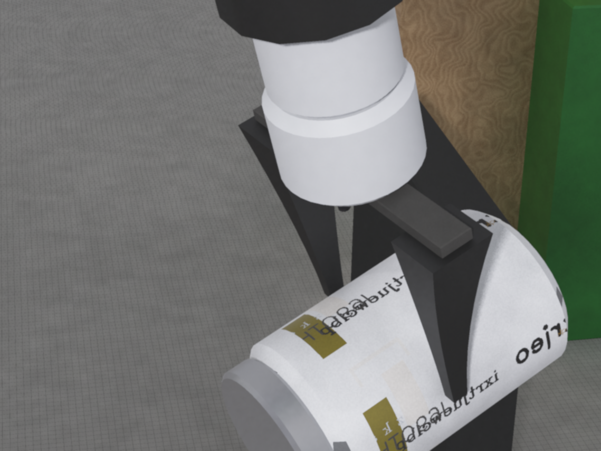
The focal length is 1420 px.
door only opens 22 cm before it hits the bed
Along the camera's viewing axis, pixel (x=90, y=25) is 463.9 cm out.
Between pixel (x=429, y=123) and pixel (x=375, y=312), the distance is 164.9 cm.
